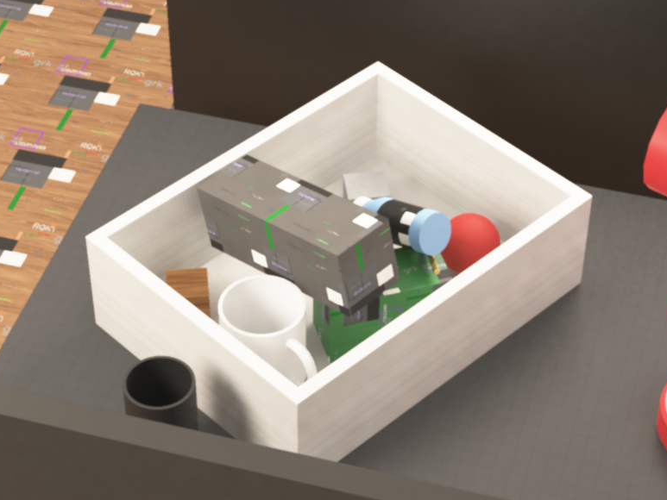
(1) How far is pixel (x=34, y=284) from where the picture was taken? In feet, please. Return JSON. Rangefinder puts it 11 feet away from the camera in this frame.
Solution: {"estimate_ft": 11}
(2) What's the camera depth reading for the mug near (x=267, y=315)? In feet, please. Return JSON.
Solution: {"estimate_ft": 6.8}
